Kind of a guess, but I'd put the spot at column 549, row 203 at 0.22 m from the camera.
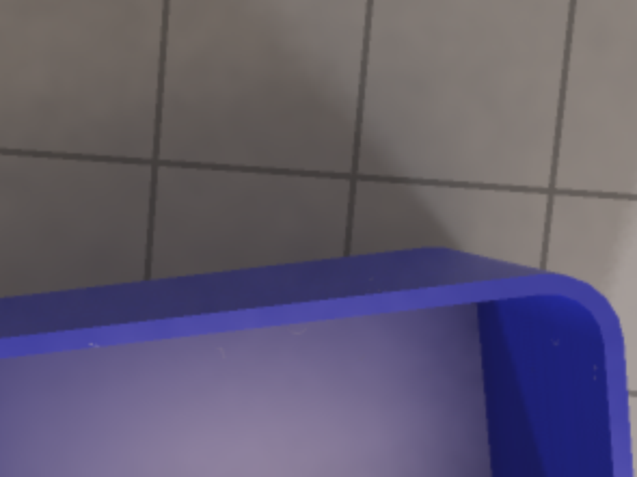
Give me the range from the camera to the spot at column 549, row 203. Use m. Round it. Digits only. 0.25
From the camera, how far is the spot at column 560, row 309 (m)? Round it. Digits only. 0.19
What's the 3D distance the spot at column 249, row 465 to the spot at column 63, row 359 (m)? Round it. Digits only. 0.05
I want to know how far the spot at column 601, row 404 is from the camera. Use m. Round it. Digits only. 0.18
